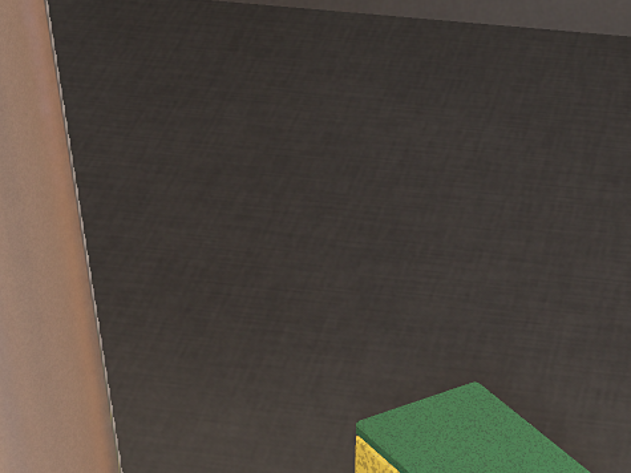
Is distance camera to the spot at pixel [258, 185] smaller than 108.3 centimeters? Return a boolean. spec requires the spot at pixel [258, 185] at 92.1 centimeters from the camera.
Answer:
False
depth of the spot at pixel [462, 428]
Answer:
106.3 centimeters
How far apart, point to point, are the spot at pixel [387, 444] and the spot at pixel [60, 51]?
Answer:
48.3 centimeters
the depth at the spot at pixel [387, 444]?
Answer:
105.2 centimeters
